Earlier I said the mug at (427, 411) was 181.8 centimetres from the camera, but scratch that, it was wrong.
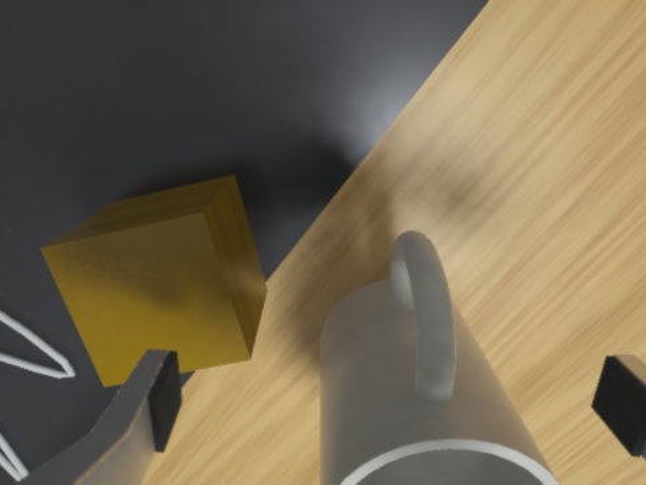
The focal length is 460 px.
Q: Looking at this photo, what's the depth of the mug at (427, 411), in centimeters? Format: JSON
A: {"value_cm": 12.1}
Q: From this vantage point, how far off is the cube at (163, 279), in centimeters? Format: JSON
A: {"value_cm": 14}
